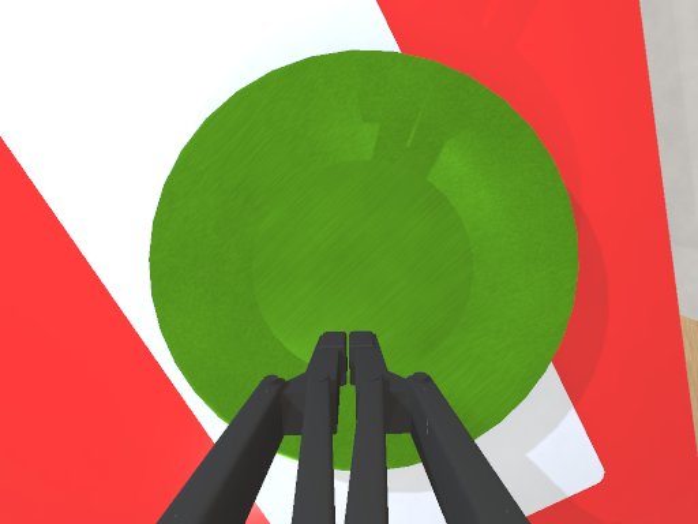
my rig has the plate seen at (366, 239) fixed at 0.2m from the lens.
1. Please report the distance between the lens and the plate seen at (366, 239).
That's 0.2m.
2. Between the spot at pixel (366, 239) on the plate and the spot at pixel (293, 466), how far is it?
0.152m
